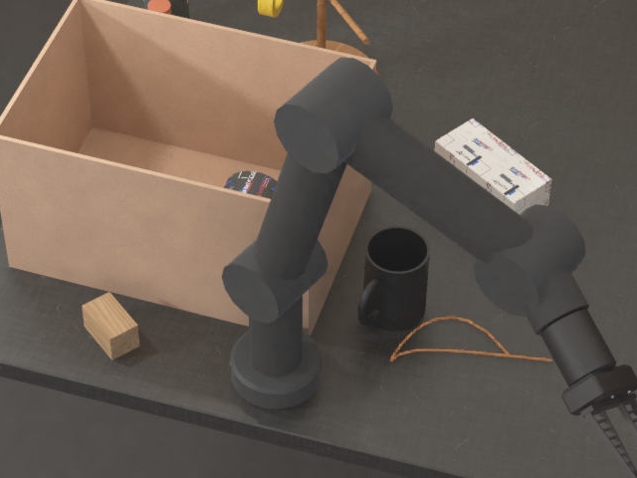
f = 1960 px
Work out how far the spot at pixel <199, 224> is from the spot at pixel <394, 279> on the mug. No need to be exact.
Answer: 0.2 meters
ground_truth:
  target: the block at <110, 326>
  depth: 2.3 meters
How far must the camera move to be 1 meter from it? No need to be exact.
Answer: 1.3 meters
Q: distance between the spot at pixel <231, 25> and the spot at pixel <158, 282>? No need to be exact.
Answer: 0.5 meters
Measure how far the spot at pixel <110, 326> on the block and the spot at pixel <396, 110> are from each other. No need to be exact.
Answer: 0.5 meters
